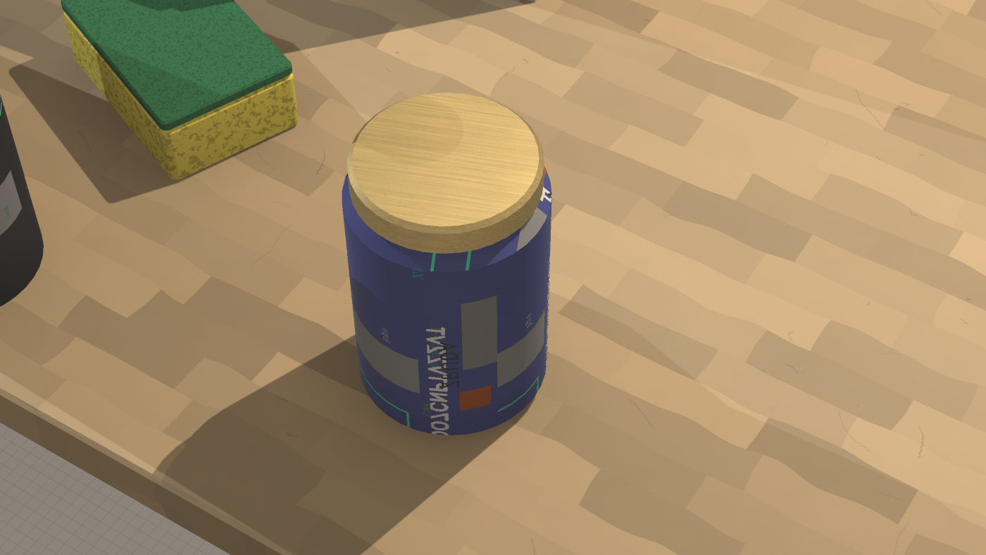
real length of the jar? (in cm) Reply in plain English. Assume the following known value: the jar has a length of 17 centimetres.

The true length of the jar, not its pixel size, is 17 cm.

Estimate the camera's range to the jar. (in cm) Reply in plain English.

The jar sits 78.2 cm from the camera.

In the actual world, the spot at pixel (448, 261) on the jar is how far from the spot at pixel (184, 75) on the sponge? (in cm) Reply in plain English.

A string stretched from the spot at pixel (448, 261) on the jar to the spot at pixel (184, 75) on the sponge would measure 27.5 cm.

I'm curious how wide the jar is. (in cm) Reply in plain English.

Measured across, the jar comes to 9.3 cm.

